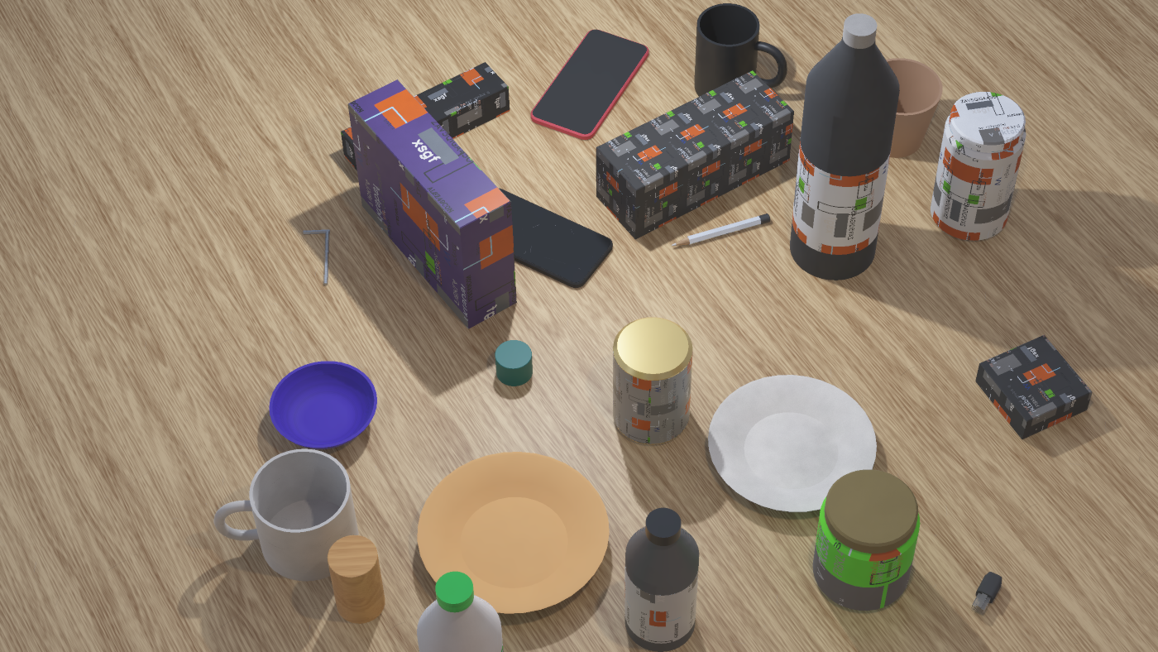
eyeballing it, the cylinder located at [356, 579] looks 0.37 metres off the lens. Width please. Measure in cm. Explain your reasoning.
Depth ≈ 182.4 cm
Endpoints: (333, 584), (380, 574)
Size in the image = sqrt((380 - 333)^2 + (584 - 574)^2) = 48 px
Focal length ≈ 2080 px
True size = depth * size in the image / focal length = 182.4 * 48 / 2080 = 4.2 cm
